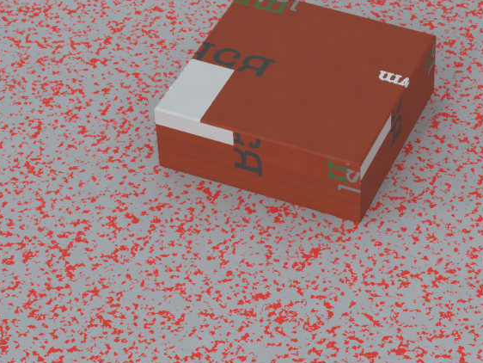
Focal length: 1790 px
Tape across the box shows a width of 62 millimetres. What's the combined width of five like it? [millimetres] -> 310 millimetres
